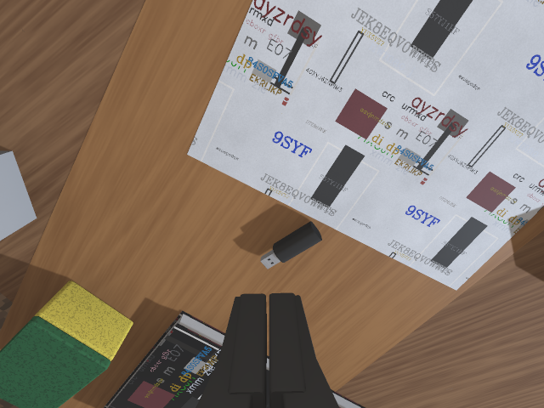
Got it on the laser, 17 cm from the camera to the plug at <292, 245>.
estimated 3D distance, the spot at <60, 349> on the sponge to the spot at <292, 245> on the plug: 15 cm.
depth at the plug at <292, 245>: 17 cm.
